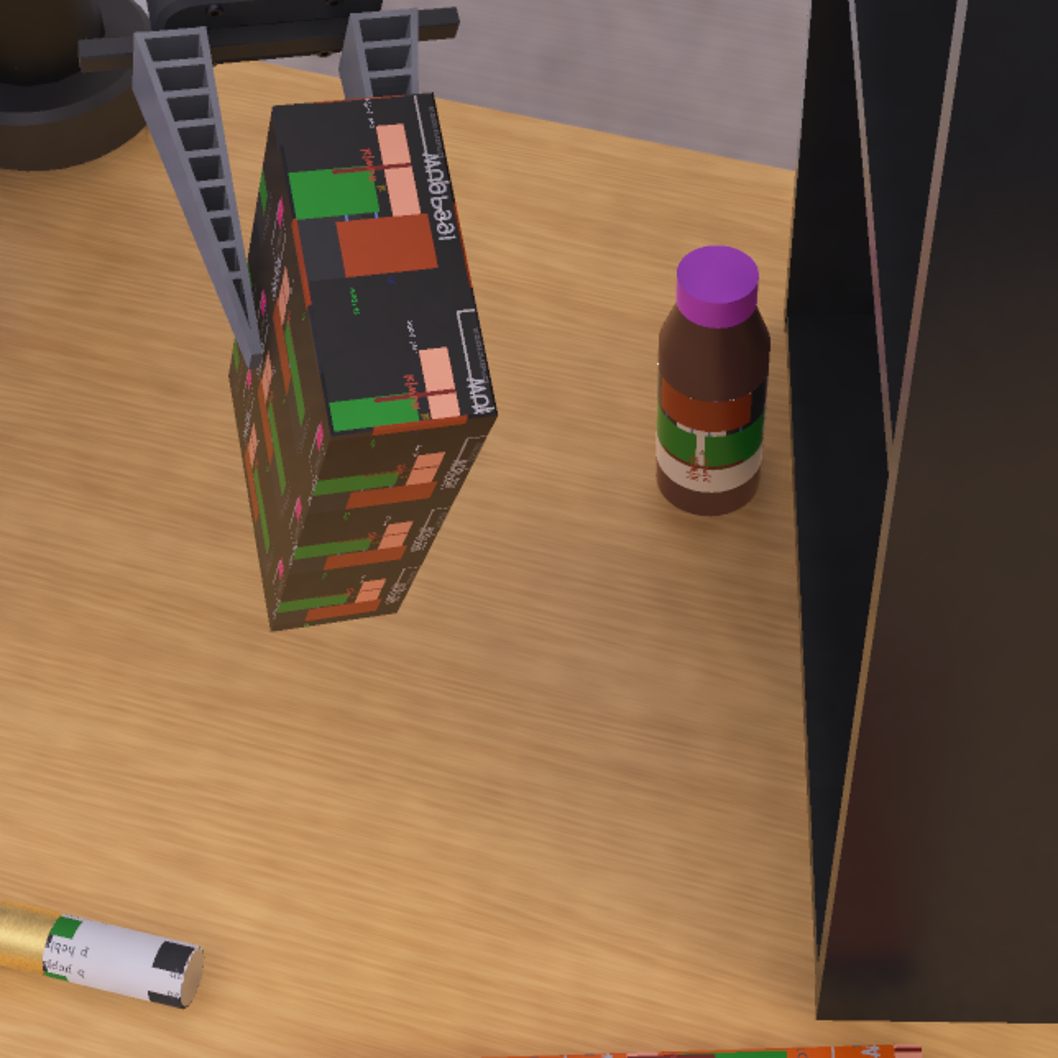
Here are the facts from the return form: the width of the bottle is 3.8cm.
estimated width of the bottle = 3.8cm.
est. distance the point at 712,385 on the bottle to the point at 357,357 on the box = 30.1cm.
